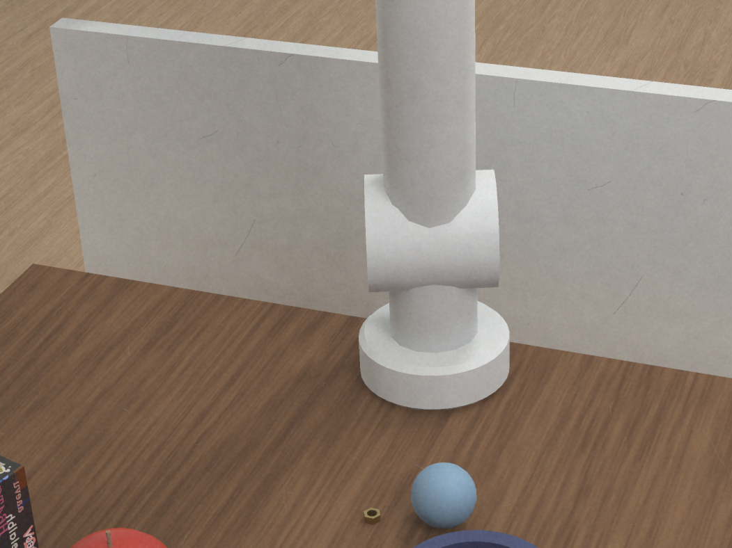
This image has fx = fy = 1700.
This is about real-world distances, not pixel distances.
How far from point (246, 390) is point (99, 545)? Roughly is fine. 10 in
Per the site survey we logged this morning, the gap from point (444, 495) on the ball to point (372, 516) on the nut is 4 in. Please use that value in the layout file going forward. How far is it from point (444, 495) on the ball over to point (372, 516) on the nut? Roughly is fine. 4 in
